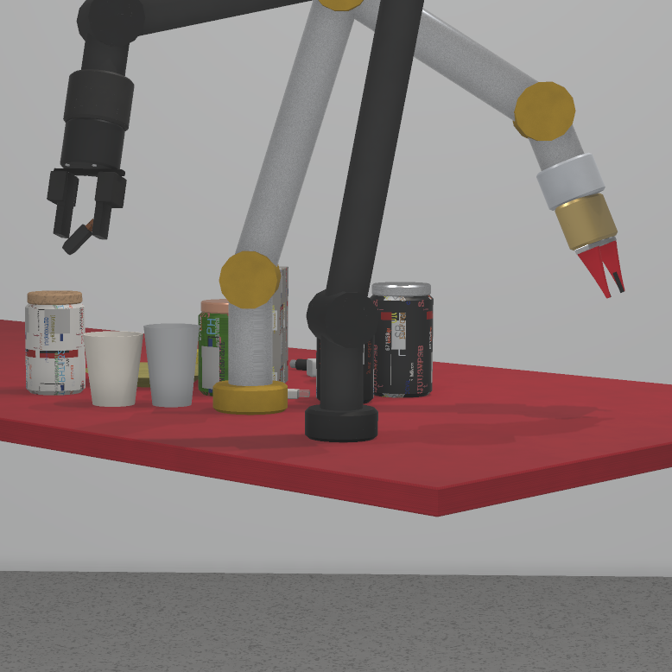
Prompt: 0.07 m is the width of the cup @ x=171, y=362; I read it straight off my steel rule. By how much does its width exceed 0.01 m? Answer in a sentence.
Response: That comes to 0.06 m.

